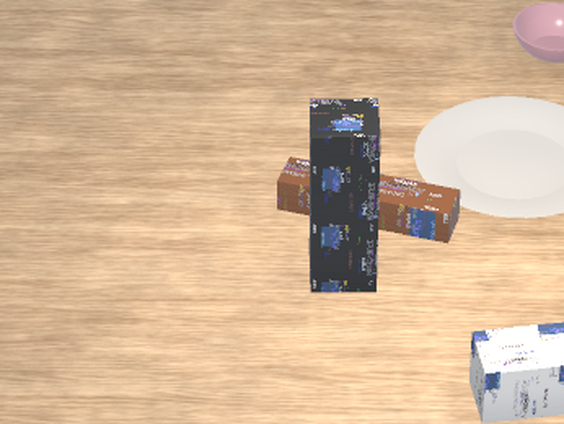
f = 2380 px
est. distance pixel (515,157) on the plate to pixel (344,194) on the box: 0.34 m
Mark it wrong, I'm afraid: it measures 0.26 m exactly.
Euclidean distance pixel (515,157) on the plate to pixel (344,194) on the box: 0.26 m
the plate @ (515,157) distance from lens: 2.11 m
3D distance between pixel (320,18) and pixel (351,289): 0.41 m
